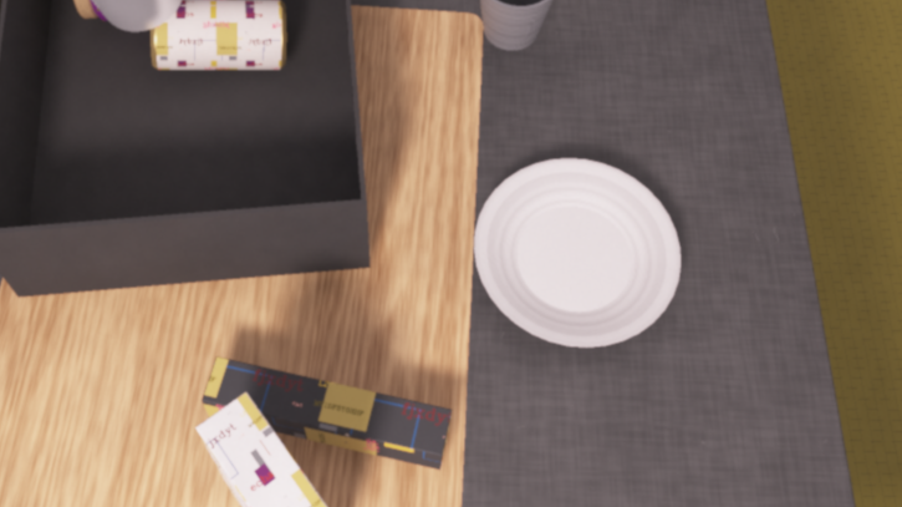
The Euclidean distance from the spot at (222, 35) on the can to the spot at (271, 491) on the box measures 44.7 cm.
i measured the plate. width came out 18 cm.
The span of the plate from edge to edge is 18 cm.
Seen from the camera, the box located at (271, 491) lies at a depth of 69.5 cm.
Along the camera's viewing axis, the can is 101.1 cm out.
